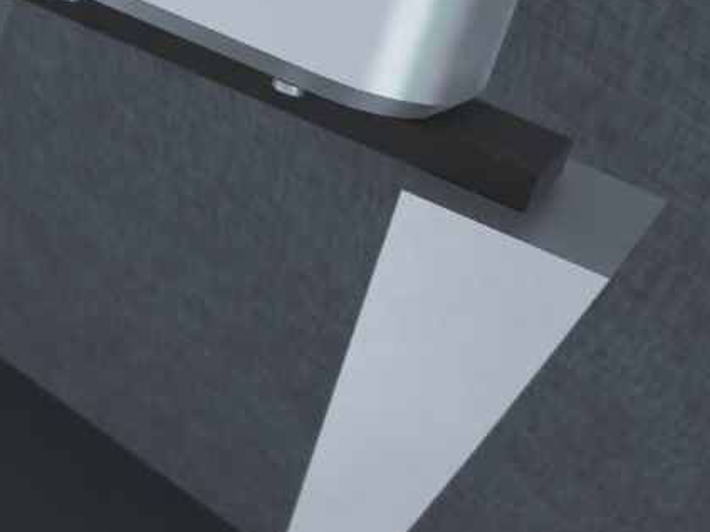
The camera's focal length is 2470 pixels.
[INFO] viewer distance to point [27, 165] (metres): 0.847
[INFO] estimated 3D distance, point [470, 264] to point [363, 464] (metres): 0.036
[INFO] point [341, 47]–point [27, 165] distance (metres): 0.536
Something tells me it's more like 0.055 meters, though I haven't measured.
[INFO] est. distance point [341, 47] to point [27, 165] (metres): 0.536
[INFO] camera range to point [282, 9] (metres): 0.323
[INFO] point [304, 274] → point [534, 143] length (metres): 0.401
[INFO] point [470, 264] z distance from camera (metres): 0.325
